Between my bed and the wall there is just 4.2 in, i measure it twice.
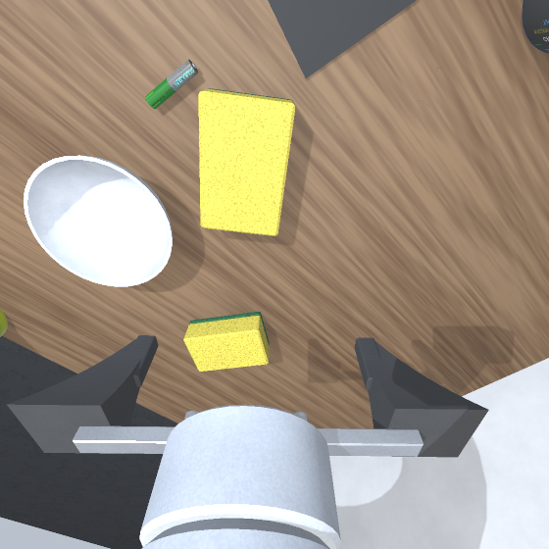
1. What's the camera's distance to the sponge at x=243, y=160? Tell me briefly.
9.5 in or so.
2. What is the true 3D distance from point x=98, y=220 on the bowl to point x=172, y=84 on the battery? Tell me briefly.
Around 5.7 in.
